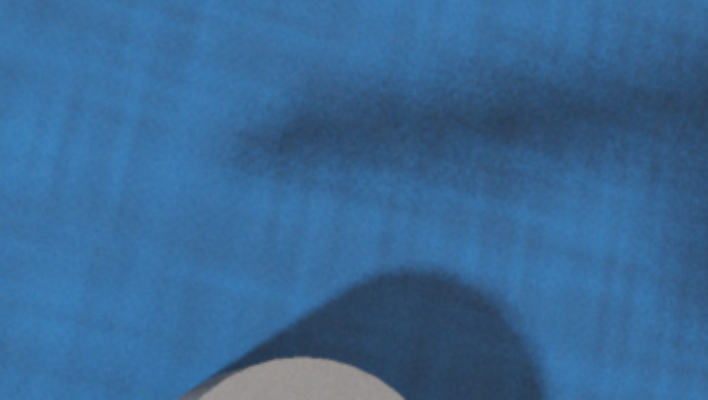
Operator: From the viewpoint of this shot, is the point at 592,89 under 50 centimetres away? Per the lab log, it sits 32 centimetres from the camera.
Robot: Yes
